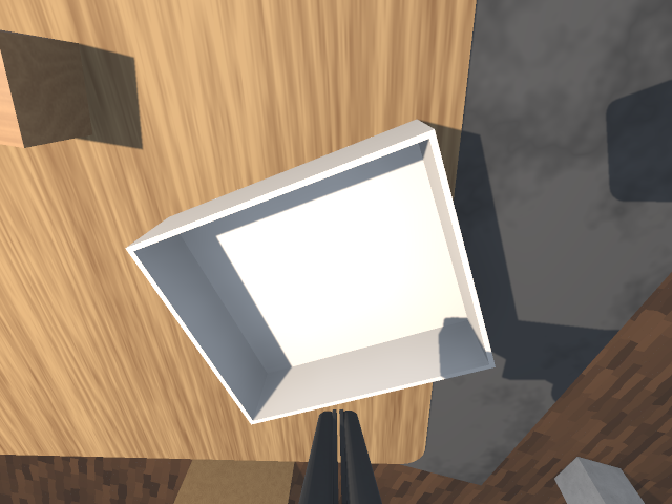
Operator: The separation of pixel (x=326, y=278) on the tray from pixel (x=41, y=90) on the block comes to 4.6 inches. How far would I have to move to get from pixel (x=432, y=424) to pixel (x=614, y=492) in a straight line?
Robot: 58.1 inches
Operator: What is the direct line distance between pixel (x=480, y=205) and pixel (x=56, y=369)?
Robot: 9.2 inches
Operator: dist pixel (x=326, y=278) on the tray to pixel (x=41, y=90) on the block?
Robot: 4.6 inches
